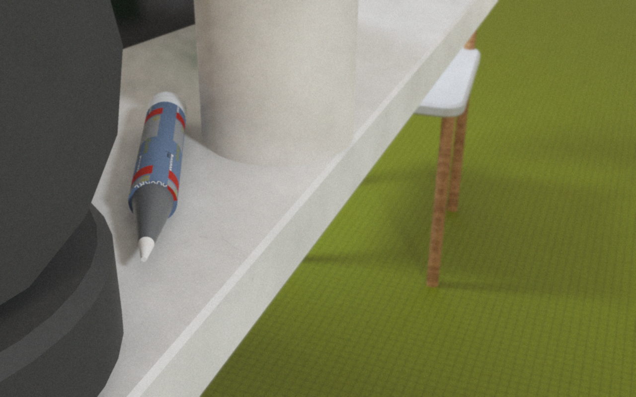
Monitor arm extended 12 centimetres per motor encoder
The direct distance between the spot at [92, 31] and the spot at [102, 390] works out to 9 centimetres.
